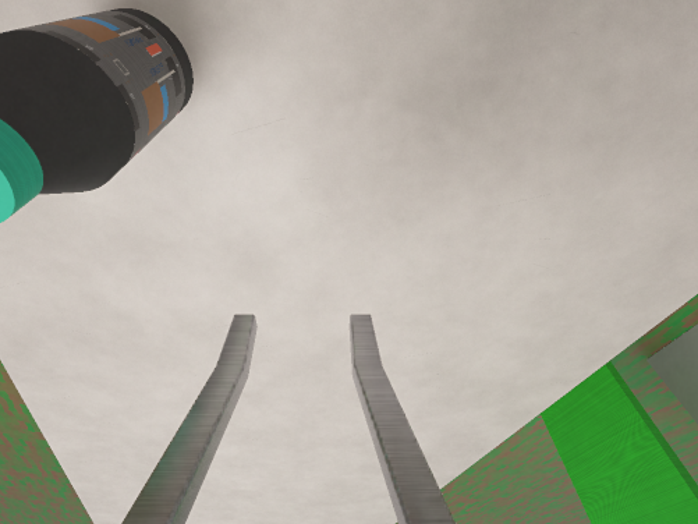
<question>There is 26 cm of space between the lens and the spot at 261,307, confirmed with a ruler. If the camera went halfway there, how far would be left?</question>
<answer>It works out to 13 cm.</answer>
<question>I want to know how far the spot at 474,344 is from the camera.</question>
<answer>It's 29.7 cm away.</answer>
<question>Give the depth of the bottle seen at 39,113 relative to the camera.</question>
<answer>The depth is 8.7 cm.</answer>
